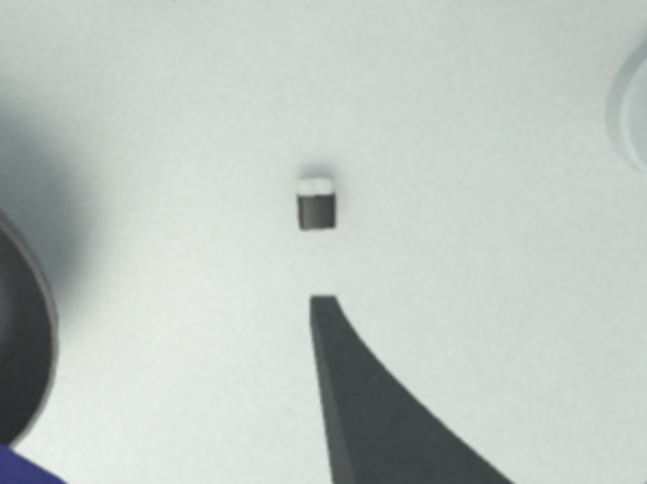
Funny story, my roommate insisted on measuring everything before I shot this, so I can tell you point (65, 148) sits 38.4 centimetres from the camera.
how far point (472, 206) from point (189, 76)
18.4 centimetres.
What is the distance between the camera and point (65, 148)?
38.4 centimetres.
